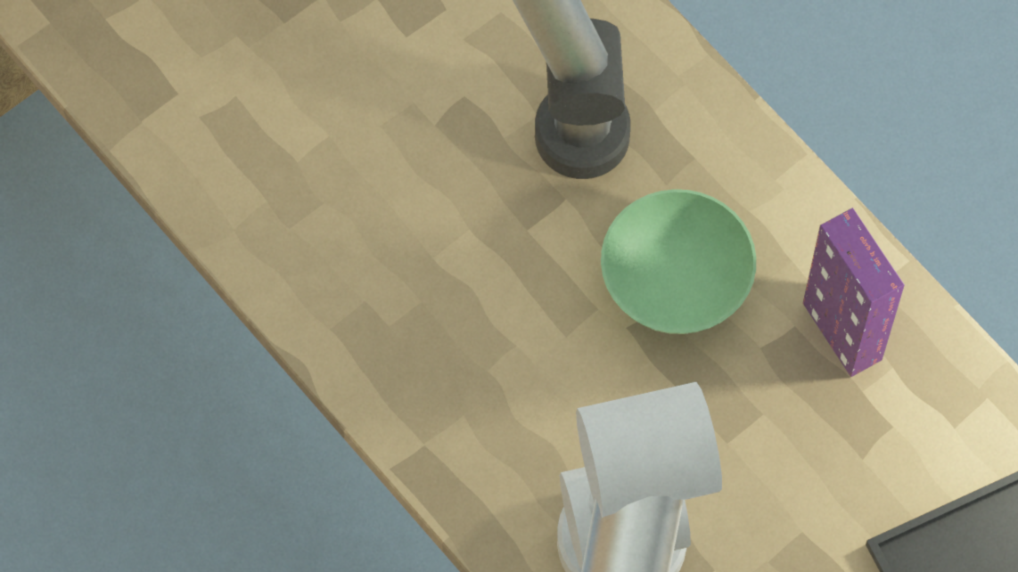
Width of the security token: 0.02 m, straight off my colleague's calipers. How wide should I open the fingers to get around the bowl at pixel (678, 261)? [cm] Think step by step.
Depth ≈ 302.2 cm
Opposite edges: (625, 207), (732, 314)
Span in pixels = √((732 − 625)² + (314 − 207)²) = 151 px
Focal length ≈ 3160 px
Physical span = depth × span in pixels / focal length = 302.2 × 151 / 3160 = 14.4 cm
